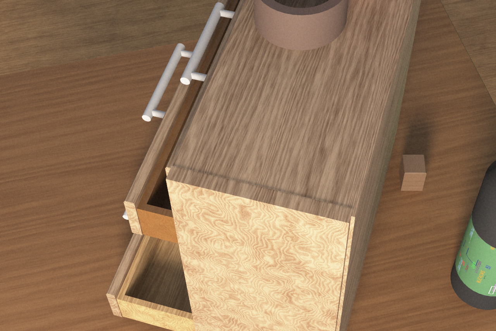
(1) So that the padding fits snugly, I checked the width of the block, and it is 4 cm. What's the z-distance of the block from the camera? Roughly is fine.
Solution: ~116 cm
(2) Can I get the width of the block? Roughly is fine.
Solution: 4 cm
